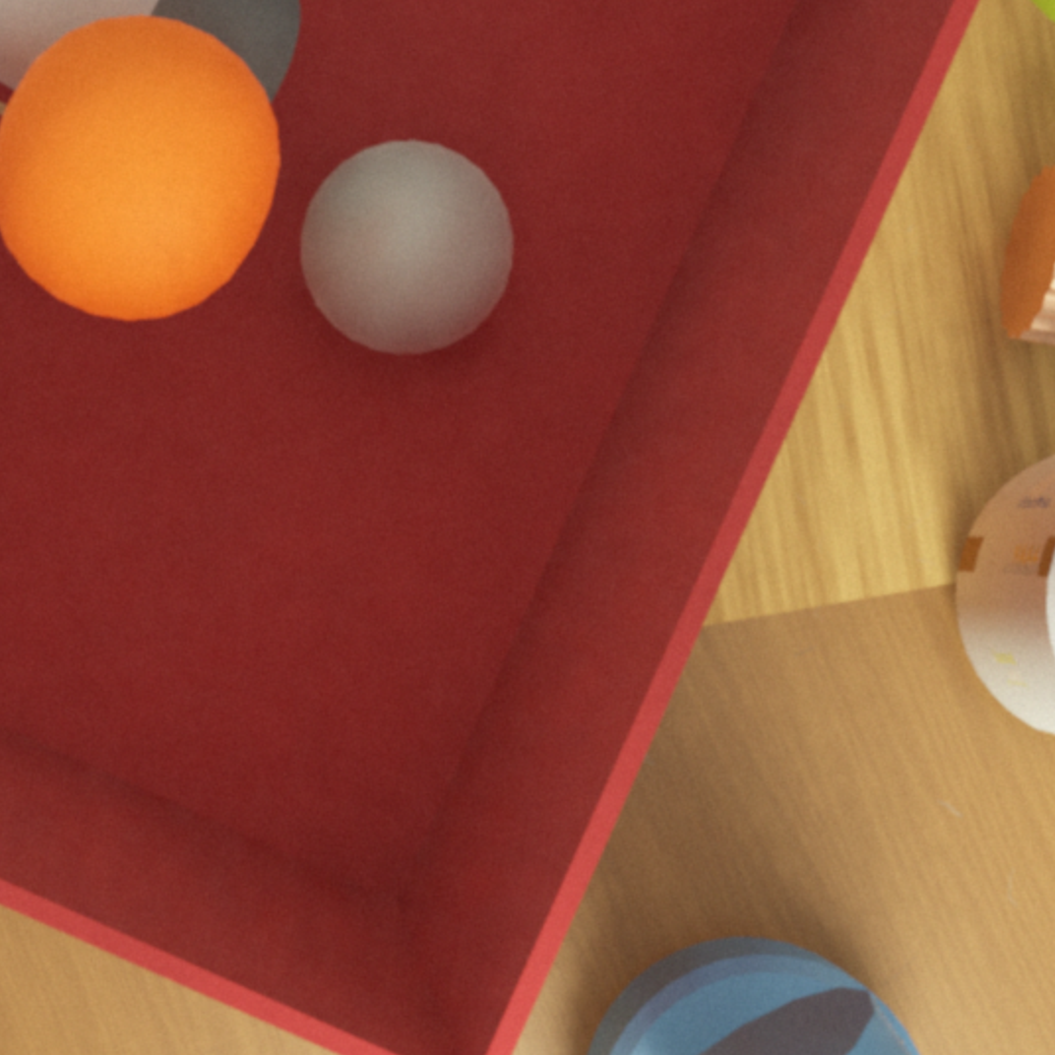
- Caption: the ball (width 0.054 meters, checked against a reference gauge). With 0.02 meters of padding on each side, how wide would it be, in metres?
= 0.094
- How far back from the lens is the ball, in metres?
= 0.584
